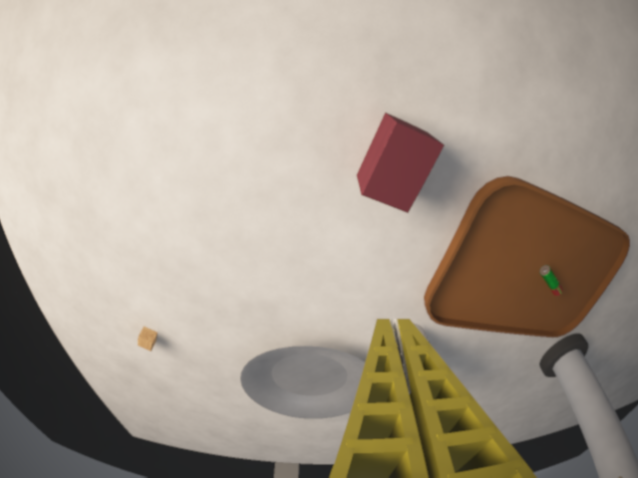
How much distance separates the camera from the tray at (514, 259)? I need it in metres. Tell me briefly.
Depth: 0.297 m.
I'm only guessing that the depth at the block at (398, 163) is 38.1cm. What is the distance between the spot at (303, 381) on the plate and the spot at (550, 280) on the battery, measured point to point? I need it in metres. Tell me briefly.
About 0.336 m, straight-line.
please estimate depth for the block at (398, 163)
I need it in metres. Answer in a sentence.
I'd estimate 0.21 m.
